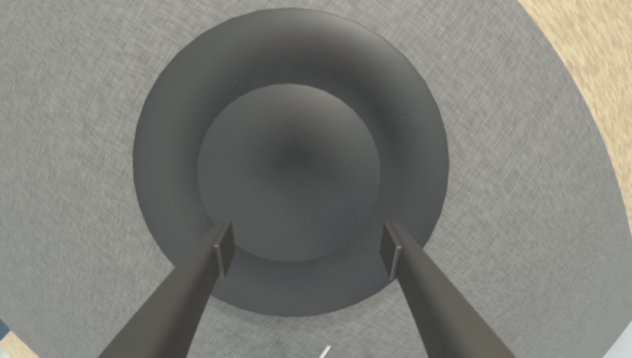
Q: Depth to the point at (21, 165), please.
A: approx. 0.173 m
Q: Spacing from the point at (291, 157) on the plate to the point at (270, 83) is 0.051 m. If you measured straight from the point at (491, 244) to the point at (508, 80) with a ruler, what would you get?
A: approx. 0.147 m
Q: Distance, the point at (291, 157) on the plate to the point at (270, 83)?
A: 0.051 m
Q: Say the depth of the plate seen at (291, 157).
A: approx. 0.183 m
